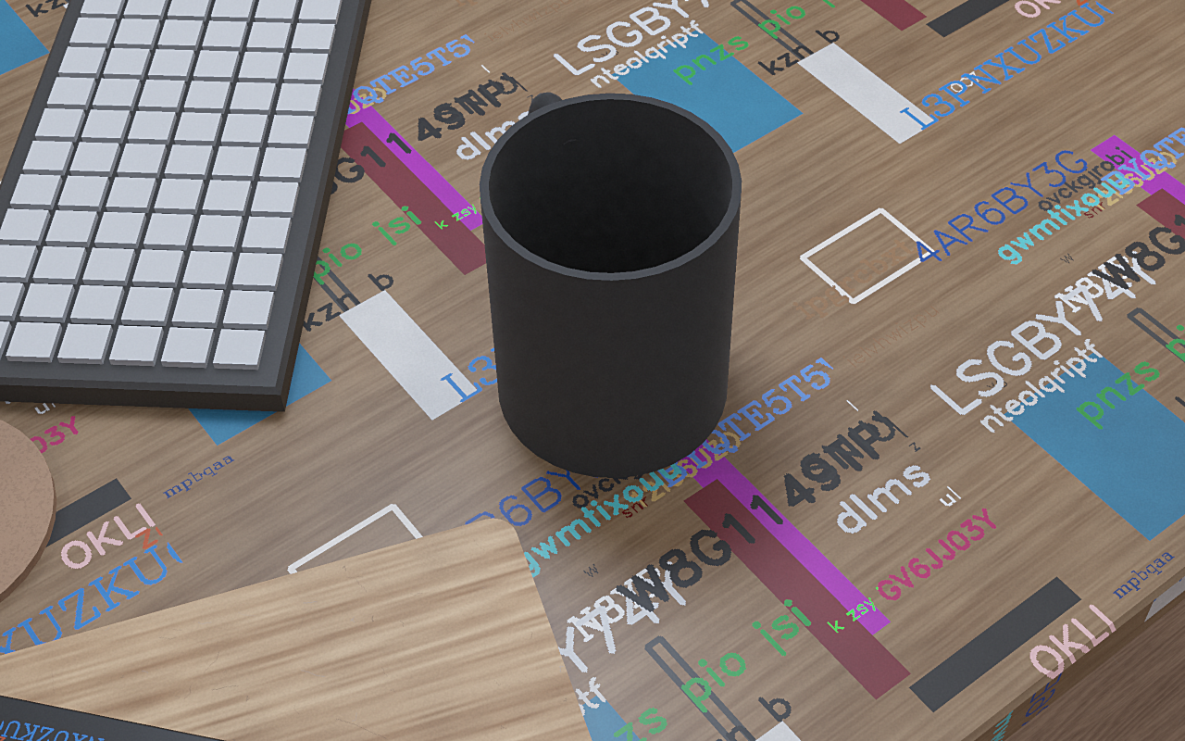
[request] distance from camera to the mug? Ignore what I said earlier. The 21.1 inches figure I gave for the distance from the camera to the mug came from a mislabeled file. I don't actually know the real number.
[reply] approx. 21.9 inches
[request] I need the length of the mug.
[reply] approx. 5.2 inches
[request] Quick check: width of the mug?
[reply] approx. 3.2 inches
